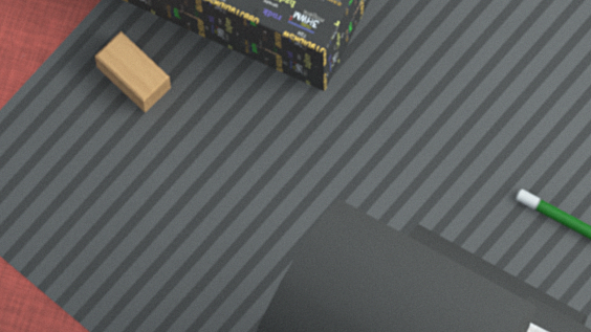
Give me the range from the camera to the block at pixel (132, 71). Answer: 8 ft
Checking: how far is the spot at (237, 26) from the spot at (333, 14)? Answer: 0.2 ft
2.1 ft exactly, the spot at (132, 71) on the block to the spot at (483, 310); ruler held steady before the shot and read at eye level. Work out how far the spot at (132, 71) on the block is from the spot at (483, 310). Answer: 2.1 ft
